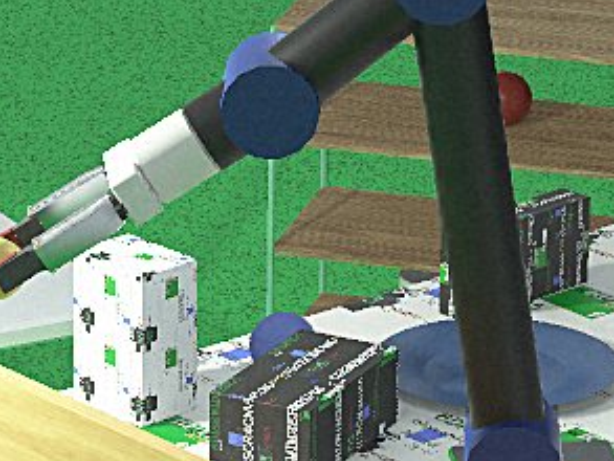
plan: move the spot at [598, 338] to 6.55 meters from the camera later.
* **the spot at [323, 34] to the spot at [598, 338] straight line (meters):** 0.86
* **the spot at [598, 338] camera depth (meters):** 5.59
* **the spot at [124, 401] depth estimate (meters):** 5.36
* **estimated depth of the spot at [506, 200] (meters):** 4.86
